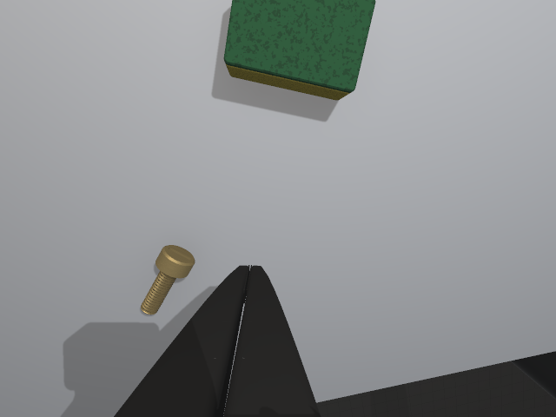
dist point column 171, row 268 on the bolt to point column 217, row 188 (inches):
3.1
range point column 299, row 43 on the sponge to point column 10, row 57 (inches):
8.9
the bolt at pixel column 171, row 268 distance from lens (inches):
9.1
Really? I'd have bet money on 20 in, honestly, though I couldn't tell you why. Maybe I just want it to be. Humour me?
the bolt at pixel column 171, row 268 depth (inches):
9.1
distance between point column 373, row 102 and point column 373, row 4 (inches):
2.9
